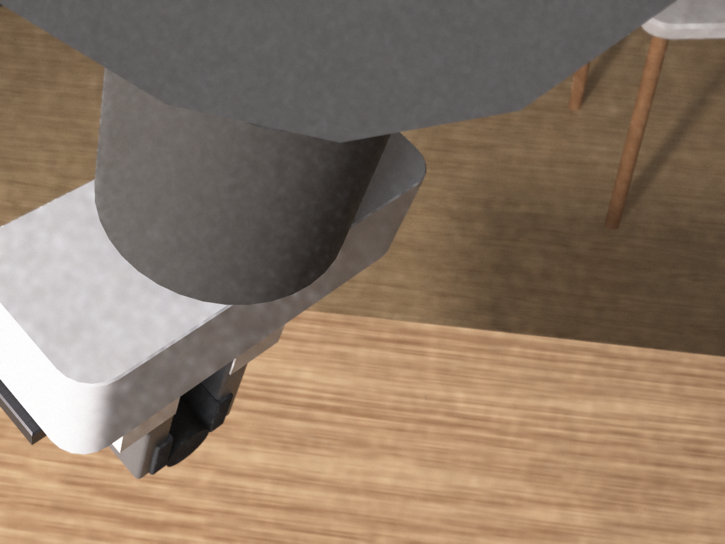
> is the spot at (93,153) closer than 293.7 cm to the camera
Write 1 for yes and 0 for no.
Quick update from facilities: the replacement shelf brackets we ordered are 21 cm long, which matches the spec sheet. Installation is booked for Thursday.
1
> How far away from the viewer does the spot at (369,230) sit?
26 cm
